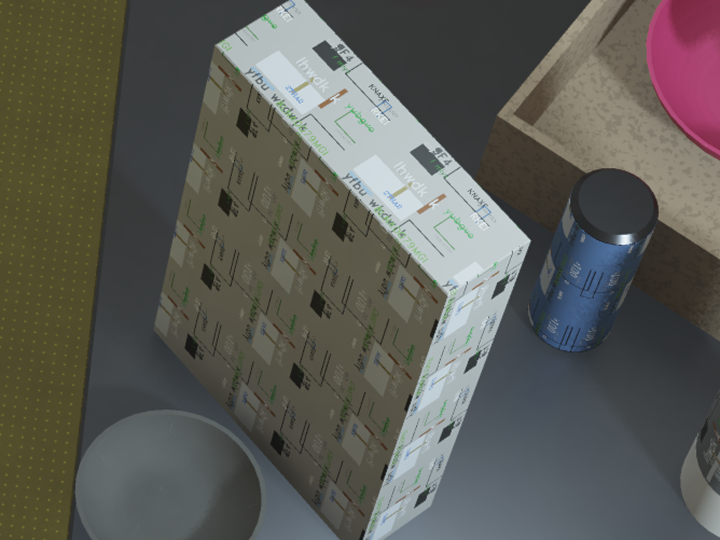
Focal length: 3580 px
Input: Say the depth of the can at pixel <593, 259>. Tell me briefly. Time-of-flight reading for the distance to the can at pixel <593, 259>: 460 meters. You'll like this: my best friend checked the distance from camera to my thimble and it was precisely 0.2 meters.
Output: I think there's been a mix-up: it looks like 2.1 meters, not 460 meters.
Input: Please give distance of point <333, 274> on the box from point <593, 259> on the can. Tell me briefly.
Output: 0.23 meters or so.
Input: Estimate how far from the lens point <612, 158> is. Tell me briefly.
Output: Close to 2.27 meters.
